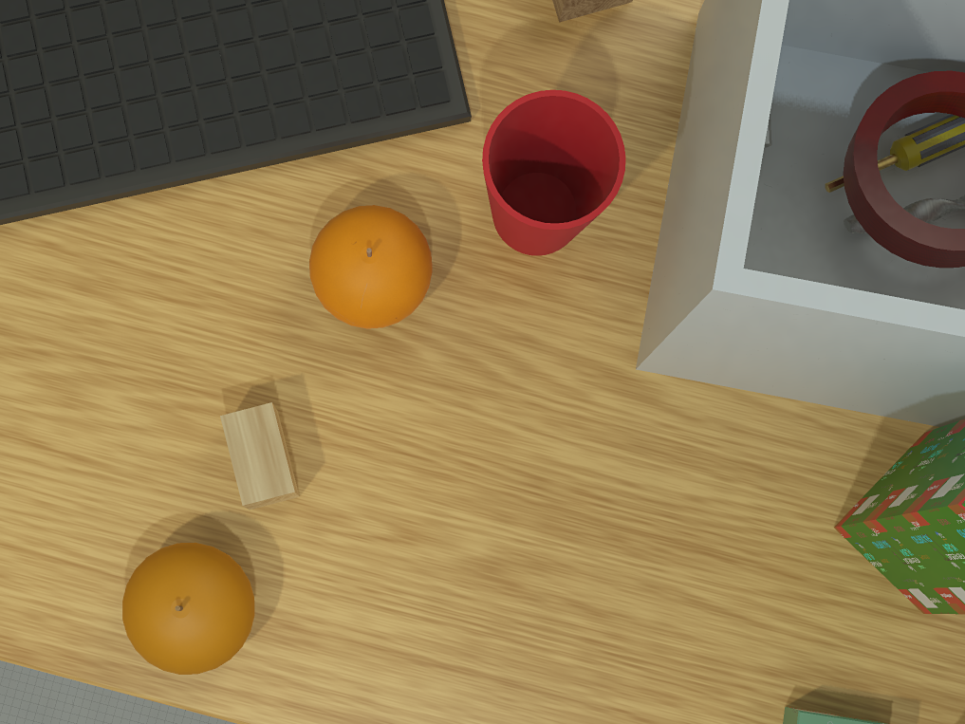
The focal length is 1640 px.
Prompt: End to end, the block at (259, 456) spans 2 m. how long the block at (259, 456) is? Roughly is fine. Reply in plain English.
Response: 2 m can't be right. It looks like about 2 in.

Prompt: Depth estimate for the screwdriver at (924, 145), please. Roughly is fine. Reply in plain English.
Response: Looks like 34 in.

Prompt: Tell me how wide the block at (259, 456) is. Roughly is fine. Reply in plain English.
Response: Around 1 in, I'd say.

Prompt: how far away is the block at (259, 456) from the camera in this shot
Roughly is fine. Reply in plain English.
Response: 33 in from the camera.

